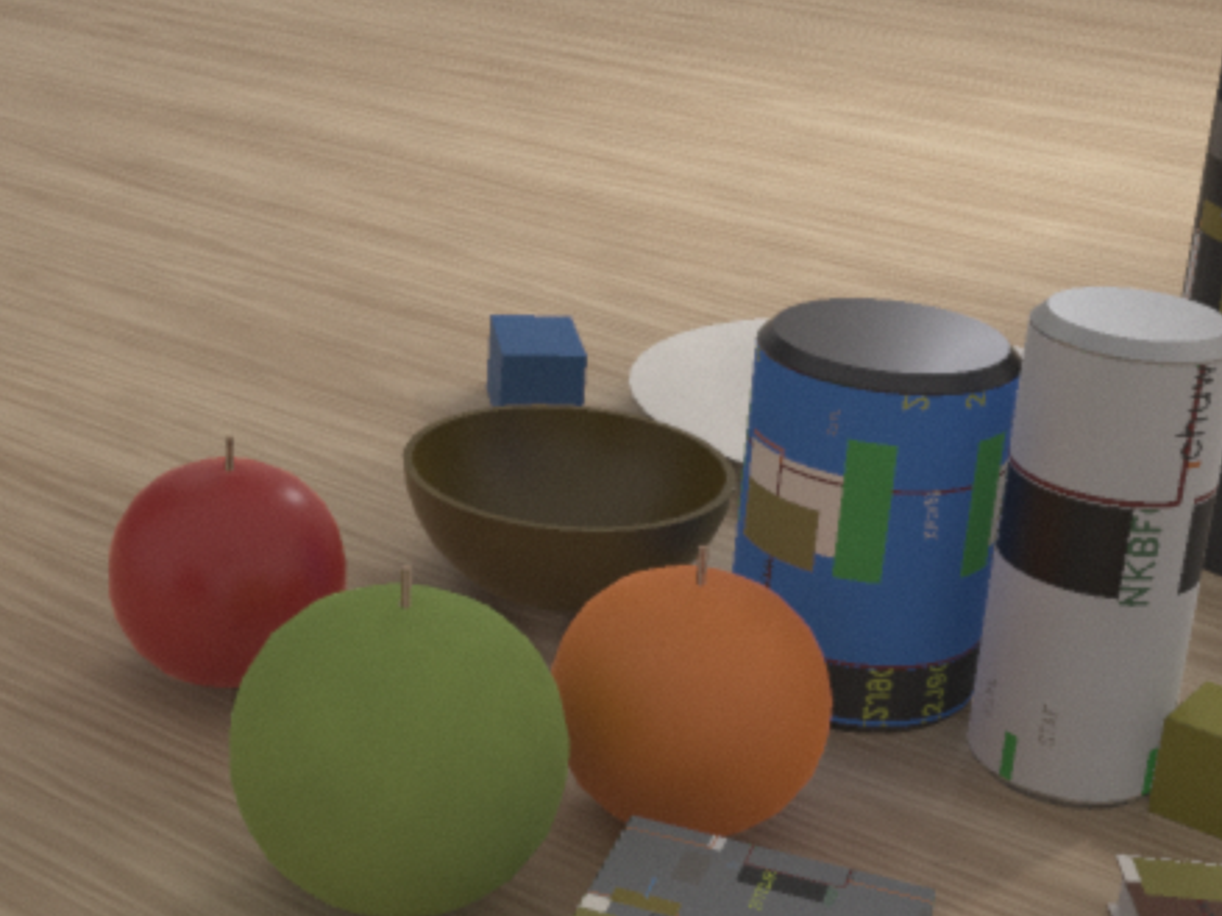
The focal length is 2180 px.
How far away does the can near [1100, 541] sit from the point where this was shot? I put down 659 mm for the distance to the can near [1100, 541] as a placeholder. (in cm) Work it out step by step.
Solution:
Real span ~ 5.1 cm
Edge pixels: (999, 529), (1201, 566)
Span in pixels = sqrt((1201 - 999)**2 + (566 - 529)**2) = 205 px
Depth = focal length * real span / span in pixels = 2180 * 5.1 / 205 = 54.2 cm
